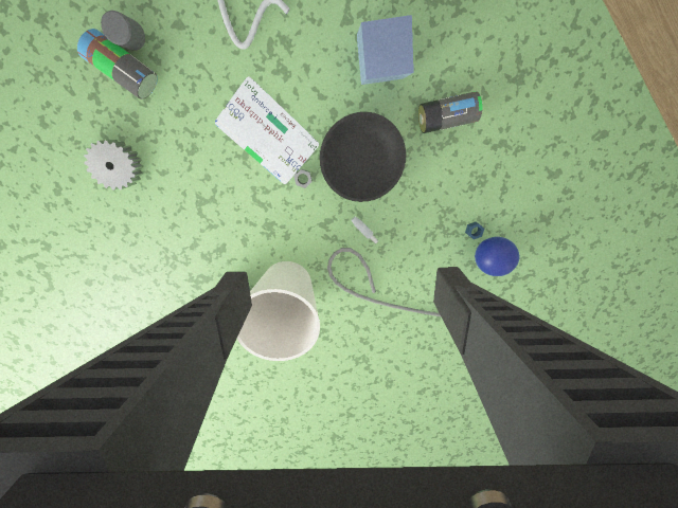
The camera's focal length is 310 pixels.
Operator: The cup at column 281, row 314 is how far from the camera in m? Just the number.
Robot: 0.35
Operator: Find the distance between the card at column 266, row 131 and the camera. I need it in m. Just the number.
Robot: 0.298
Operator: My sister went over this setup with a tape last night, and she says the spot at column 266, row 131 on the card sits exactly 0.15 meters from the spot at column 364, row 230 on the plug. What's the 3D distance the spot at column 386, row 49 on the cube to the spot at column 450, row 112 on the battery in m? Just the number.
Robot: 0.085
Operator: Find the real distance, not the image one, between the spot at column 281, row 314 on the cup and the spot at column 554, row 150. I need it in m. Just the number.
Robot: 0.363
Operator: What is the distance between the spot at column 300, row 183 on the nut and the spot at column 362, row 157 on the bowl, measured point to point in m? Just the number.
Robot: 0.073
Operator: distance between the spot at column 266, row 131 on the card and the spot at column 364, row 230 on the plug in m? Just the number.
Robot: 0.15
